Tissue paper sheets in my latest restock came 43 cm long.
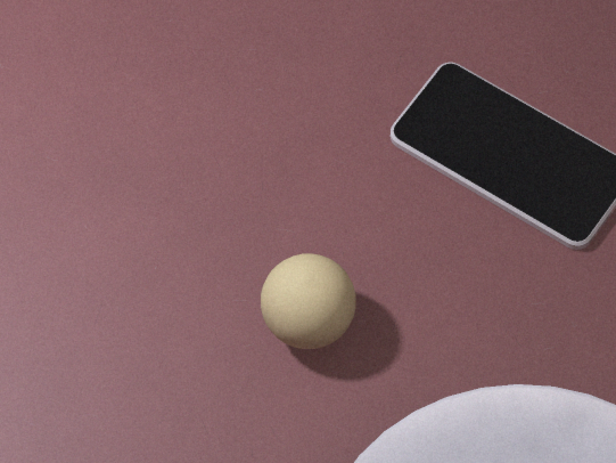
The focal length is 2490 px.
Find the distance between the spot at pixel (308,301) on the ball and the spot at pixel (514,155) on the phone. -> It's about 18 cm.
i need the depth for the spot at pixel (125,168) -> 156 cm or so.
